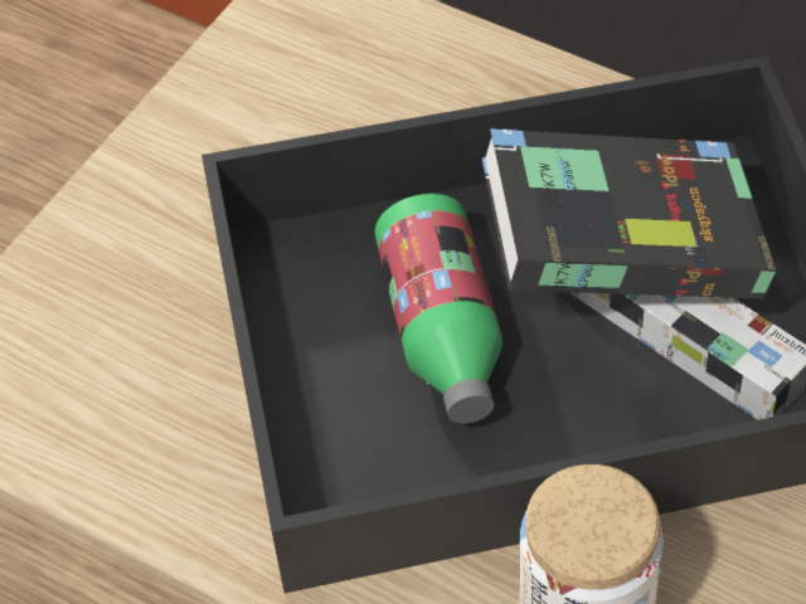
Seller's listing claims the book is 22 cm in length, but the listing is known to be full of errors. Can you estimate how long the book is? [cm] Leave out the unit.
17.4
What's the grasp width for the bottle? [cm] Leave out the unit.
6.2
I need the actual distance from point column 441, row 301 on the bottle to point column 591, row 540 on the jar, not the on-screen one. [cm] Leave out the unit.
22.5
